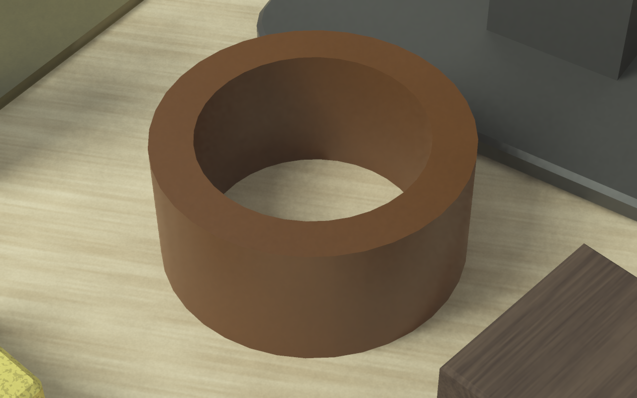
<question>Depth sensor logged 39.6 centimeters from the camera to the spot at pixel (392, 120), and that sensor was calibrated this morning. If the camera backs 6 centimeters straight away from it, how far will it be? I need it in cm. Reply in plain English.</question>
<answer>Going by the figure you gave, it's 45.6 centimeters.</answer>
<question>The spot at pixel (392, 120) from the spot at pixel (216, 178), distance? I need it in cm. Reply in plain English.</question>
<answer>5.4 centimeters</answer>
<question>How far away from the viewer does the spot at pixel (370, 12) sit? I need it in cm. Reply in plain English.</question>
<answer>Depth: 45.6 centimeters.</answer>
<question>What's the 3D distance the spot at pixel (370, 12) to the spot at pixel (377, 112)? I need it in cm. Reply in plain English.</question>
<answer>6.8 centimeters</answer>
